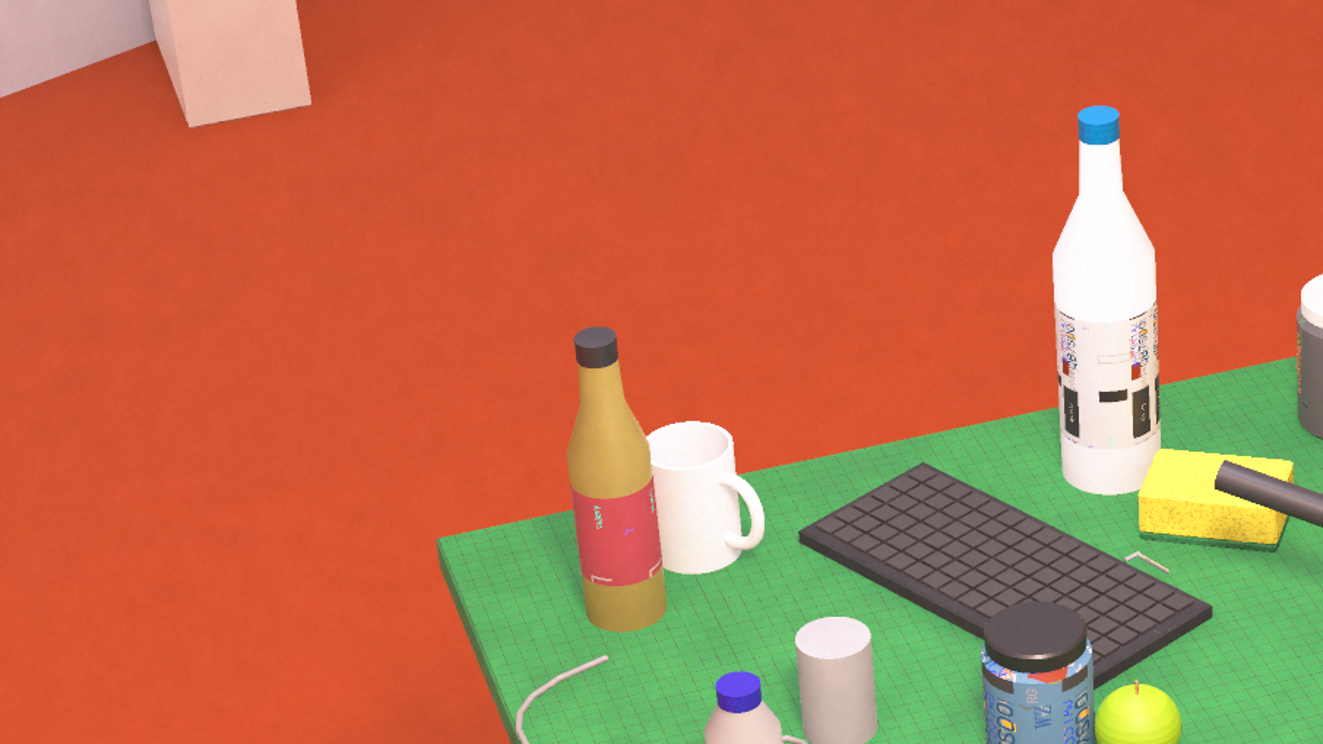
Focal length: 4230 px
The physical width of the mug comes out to 0.07 m.
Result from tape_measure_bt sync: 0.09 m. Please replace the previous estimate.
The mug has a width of 0.09 m.
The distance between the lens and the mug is 3.75 m.
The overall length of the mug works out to 0.13 m.
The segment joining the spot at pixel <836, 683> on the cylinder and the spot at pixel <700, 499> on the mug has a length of 0.31 m.
